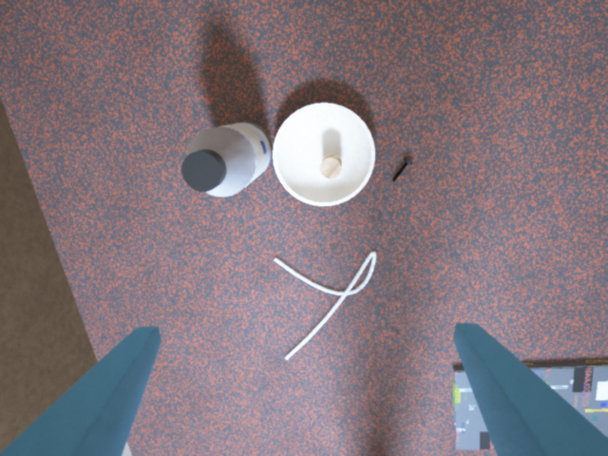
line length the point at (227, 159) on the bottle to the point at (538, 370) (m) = 0.417
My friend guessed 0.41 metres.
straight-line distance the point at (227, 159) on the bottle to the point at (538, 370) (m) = 0.417
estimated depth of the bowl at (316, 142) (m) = 0.395
